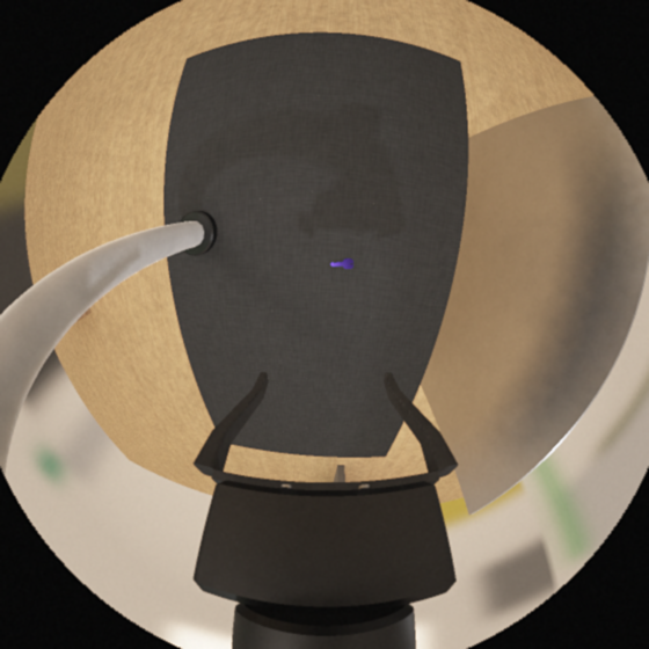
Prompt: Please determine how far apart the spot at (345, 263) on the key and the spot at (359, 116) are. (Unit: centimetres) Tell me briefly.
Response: Close to 28.6 centimetres.

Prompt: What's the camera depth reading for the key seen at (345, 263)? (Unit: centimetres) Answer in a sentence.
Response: The depth is 38.8 centimetres.

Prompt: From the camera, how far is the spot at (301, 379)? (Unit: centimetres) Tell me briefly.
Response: 51.8 centimetres from the camera.

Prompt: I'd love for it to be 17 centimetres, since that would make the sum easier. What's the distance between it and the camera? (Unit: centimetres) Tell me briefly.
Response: 51.8 centimetres, roughly.

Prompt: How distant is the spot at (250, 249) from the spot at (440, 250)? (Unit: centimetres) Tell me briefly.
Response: About 36.4 centimetres, straight-line.

